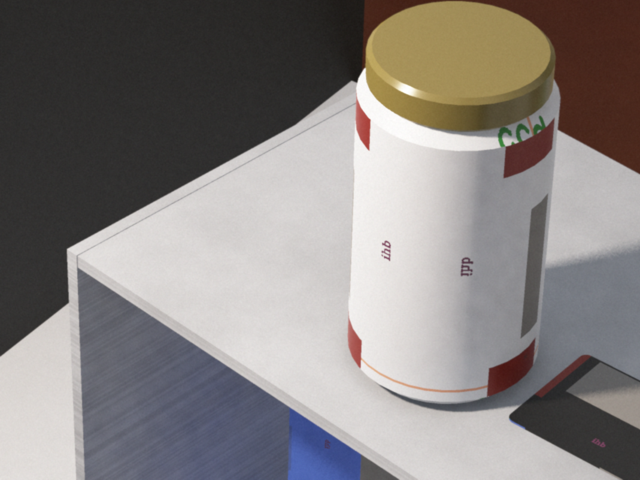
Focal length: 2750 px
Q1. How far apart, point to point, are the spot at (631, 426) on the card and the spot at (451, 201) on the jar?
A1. Around 12.7 centimetres.

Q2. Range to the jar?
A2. 102.1 centimetres.

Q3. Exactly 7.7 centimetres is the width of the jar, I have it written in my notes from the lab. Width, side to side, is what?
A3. The answer is 7.7 centimetres.

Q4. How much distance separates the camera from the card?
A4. It's 109.8 centimetres away.

